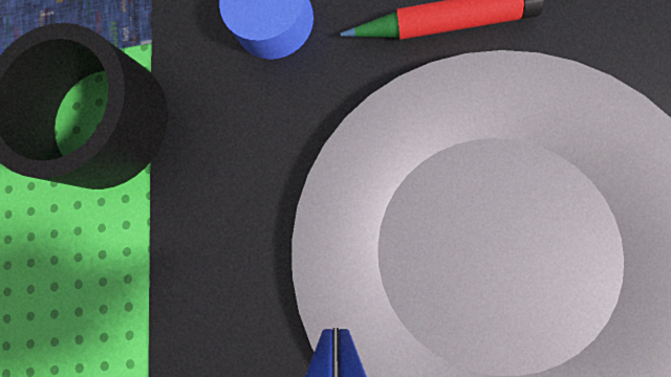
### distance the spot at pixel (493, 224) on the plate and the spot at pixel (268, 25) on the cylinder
0.18 m.

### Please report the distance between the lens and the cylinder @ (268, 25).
0.27 m.

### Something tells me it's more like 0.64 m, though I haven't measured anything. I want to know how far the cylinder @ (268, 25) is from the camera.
0.27 m.

